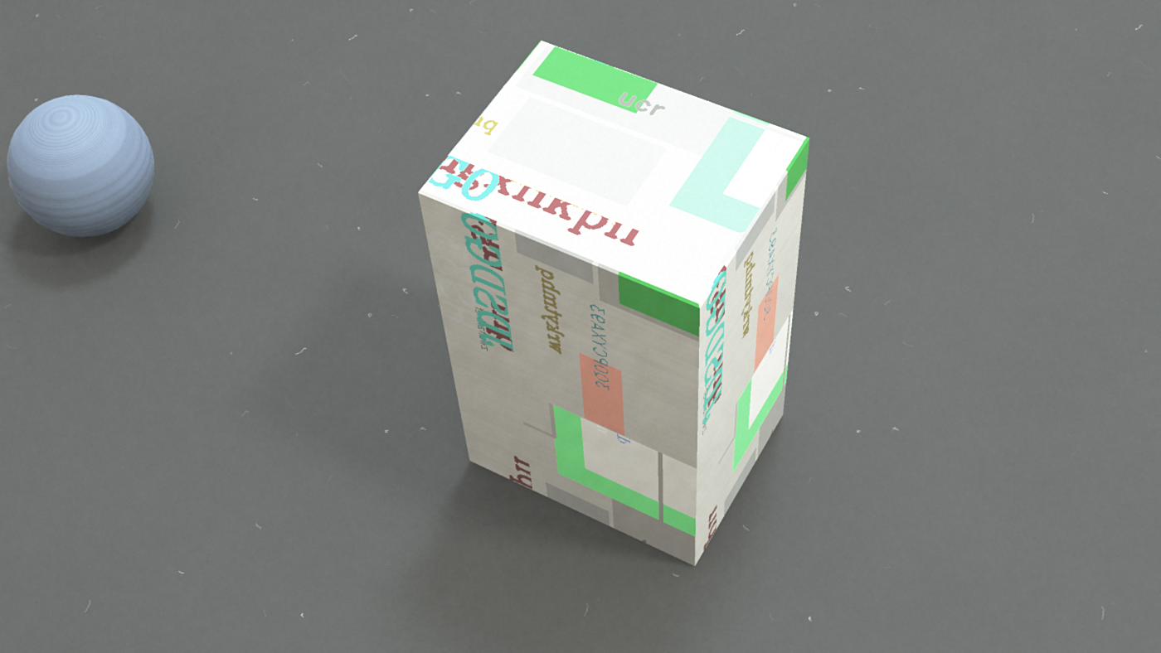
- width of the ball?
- 0.055 meters.
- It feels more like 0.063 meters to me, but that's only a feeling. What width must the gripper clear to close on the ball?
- 0.055 meters.
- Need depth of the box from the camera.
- 0.458 meters.
